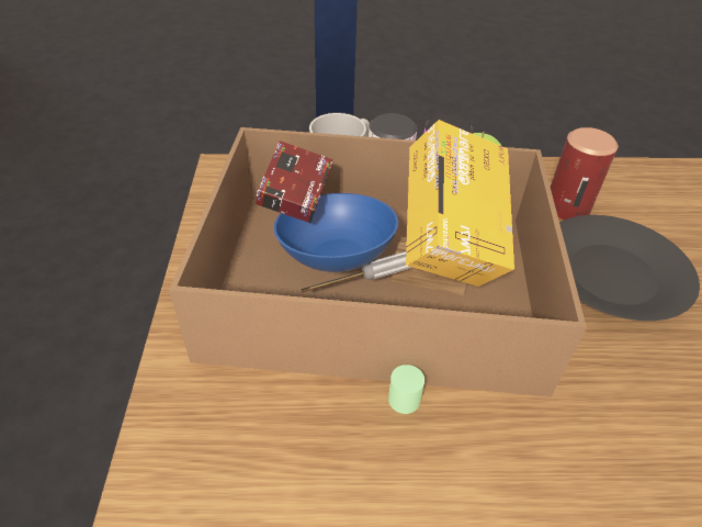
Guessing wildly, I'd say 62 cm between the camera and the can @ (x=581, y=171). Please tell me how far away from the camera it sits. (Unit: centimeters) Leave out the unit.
76
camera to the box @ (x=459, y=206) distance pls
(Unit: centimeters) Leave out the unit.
57.5
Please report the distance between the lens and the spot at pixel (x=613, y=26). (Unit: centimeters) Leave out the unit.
336.7
